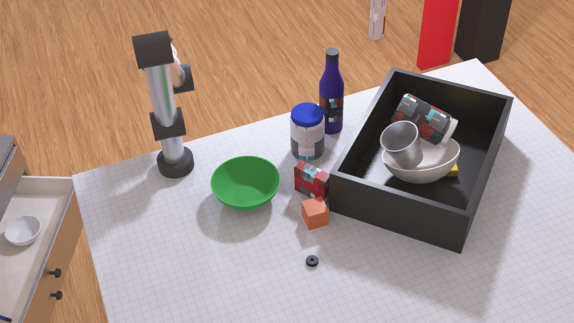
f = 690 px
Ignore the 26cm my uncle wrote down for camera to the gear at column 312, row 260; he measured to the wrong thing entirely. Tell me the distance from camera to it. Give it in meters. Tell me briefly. Looks like 1.44 meters.
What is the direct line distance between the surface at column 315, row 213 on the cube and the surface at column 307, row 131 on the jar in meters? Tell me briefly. 0.21 meters or so.
